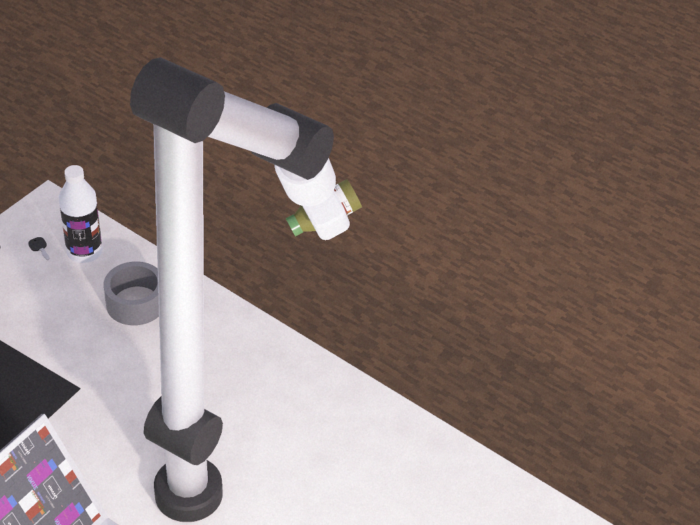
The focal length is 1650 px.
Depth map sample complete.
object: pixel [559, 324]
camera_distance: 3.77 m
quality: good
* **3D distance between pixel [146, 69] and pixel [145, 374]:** 0.77 m
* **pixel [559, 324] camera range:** 3.77 m
